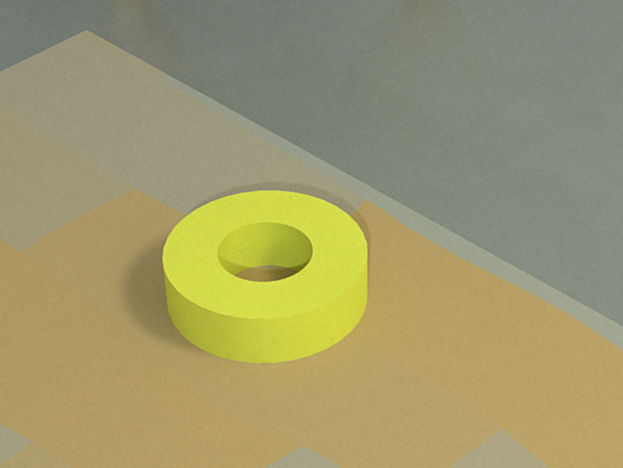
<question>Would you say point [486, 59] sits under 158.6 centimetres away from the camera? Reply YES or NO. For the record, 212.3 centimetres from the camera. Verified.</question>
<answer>NO</answer>
